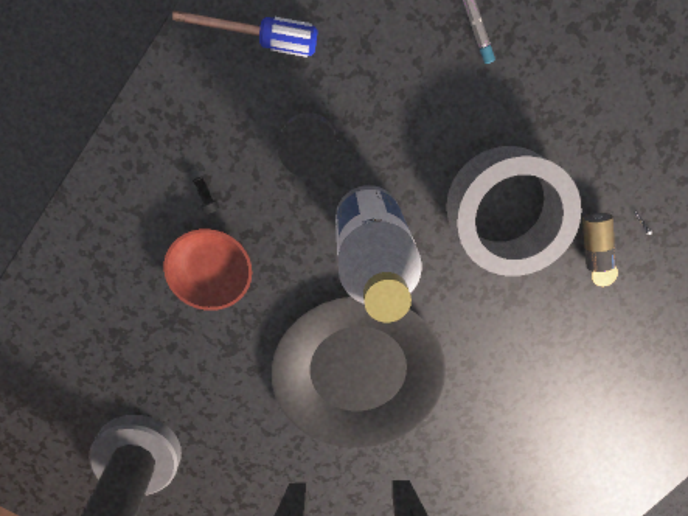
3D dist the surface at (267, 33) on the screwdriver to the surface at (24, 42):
91.5 centimeters.
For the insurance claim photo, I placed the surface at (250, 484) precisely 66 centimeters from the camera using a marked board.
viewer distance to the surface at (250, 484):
66 centimeters.
